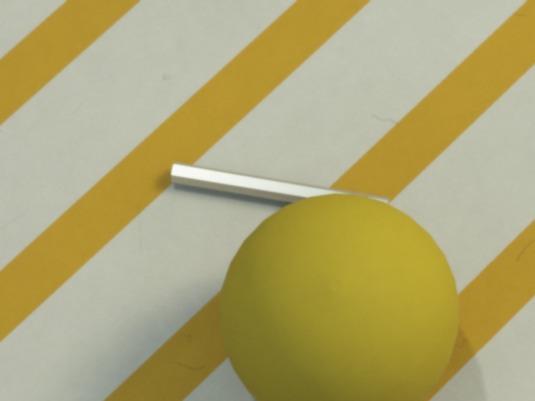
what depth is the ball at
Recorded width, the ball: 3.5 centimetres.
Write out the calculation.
Real size = 3.5 cm (from the question)
Edge pixels: (253, 231), (425, 395)
Size in the image = √((425 - 253)² + (395 - 231)²) = 238 px
Focal length ≈ 1560 px
Depth = focal length · real size / size in the image = 1560 · 3.5 / 238 = 22.9 cm
